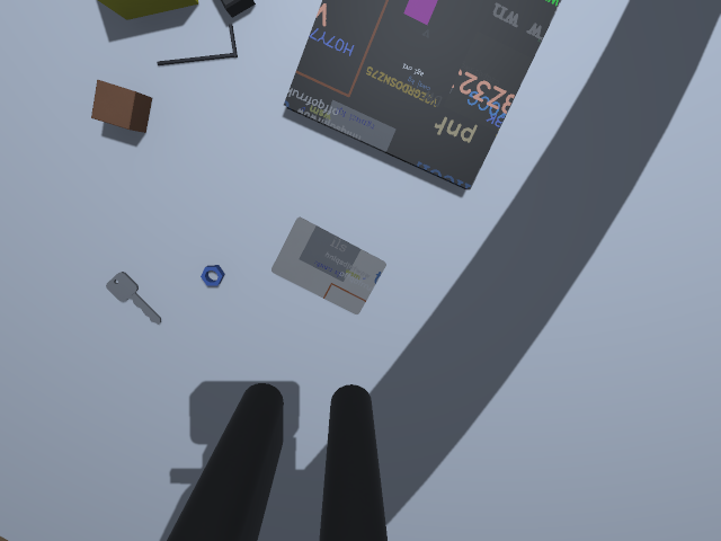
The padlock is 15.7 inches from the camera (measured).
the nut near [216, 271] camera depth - 14.1 inches
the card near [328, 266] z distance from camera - 14.4 inches
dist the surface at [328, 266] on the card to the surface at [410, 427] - 6.9 inches
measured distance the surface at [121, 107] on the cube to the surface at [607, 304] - 16.8 inches
